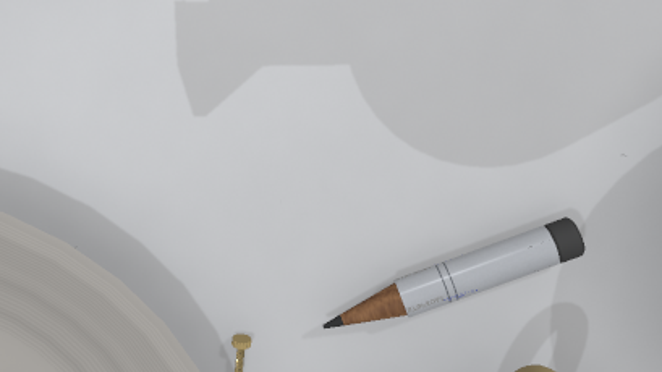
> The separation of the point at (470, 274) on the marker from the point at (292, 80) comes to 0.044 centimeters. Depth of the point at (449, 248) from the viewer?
28.2 centimeters
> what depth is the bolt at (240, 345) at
27.8 centimeters
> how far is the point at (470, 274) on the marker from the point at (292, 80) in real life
It looks closer to 9.1 centimeters, so I'd double-check that 0.044 centimeters.
